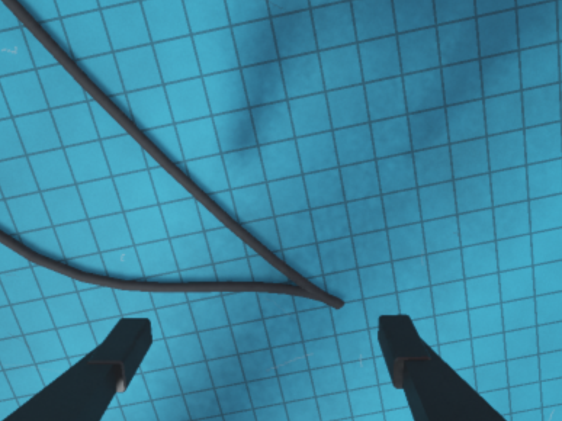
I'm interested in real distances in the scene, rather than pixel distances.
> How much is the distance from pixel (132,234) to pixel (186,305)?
1.7 inches.
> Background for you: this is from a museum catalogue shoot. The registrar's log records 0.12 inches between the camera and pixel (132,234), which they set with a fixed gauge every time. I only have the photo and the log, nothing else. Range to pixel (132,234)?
That 0.12 inches doesn't fit this picture. I'd estimate 9.2 inches.
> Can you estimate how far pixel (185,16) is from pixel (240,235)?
3.7 inches.
